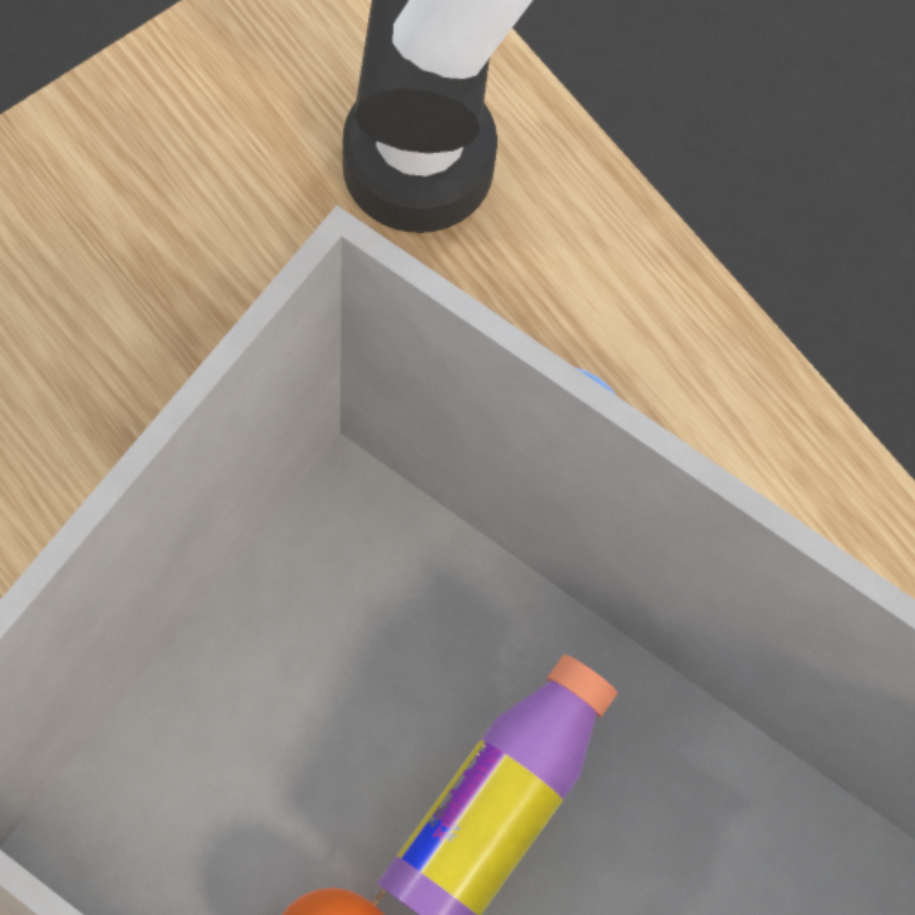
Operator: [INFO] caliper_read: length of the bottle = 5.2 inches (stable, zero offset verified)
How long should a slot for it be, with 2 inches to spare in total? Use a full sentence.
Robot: That would be 7.2 inches.
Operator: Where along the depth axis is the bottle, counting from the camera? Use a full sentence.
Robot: Seen from the camera, the bottle lies at a depth of 40 inches.
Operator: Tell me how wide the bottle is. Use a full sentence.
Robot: The bottle measures 1.7 inches across.
